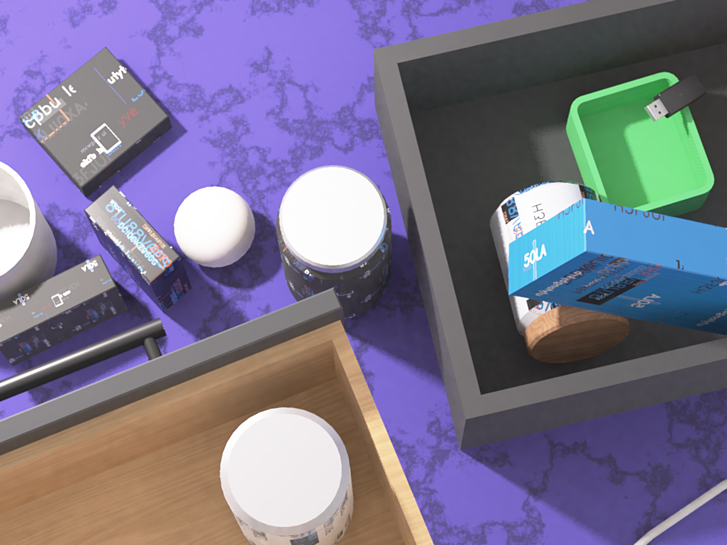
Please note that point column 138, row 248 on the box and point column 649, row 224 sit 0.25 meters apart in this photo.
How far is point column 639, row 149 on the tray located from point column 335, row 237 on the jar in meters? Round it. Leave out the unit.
0.2

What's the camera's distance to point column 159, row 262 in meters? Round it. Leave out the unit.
1.06

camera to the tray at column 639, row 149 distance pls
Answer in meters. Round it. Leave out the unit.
1.14

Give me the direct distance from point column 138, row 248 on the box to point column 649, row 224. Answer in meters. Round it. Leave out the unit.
0.25

